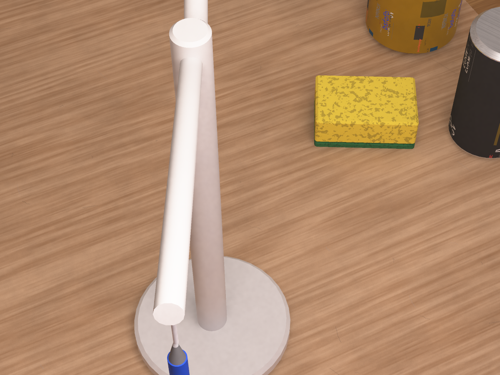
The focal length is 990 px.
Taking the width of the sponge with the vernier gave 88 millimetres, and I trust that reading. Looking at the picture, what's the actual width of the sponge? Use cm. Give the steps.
Actual span = 8.8 cm (as stated)
So the width is 8.8 cm.
